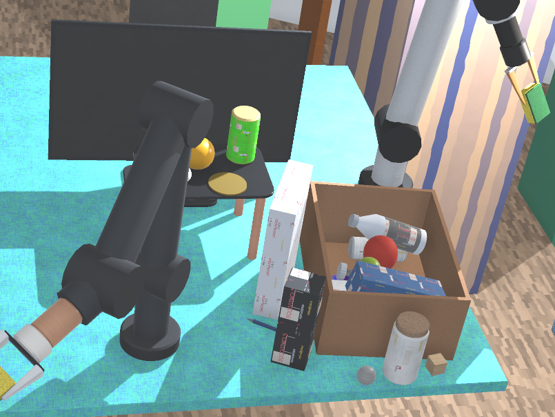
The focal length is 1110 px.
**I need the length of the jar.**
0.16 meters

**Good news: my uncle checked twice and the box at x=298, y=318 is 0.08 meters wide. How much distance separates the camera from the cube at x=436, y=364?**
2.44 meters

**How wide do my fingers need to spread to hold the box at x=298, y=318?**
0.08 meters

